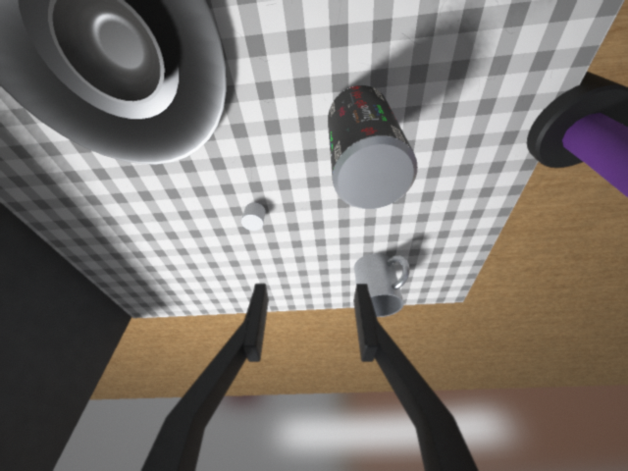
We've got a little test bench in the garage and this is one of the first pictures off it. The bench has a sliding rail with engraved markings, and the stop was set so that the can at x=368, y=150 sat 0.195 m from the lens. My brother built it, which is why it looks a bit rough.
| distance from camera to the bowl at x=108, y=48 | 0.248 m. |
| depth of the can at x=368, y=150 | 0.195 m. |
